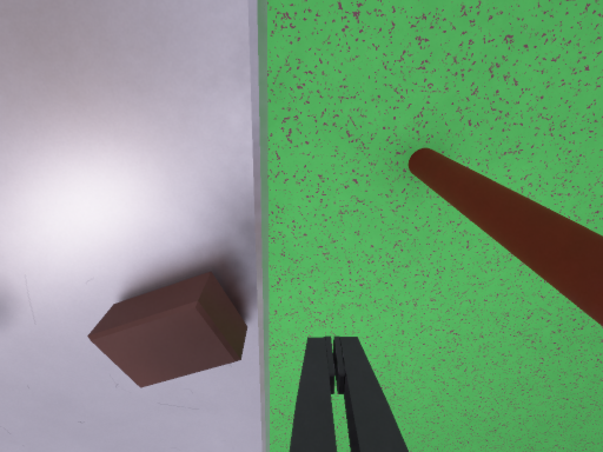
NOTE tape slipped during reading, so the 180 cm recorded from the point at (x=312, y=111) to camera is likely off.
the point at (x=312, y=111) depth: 80.3 cm.
